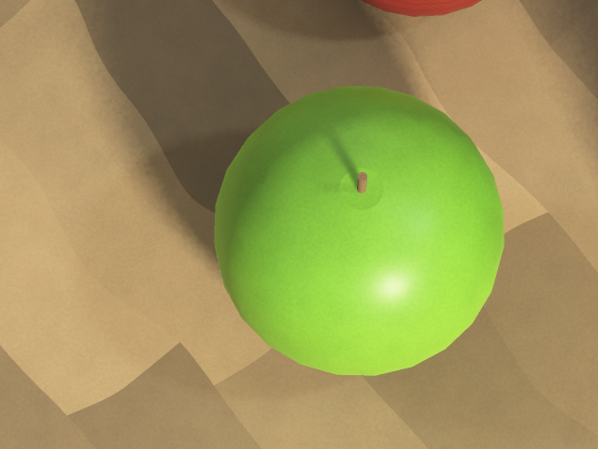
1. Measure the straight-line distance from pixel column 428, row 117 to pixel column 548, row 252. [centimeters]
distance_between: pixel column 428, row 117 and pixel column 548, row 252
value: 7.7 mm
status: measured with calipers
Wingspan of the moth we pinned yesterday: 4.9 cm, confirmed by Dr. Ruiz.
About 7.7 cm, going by the photo. Is 7.7 mm a typo?
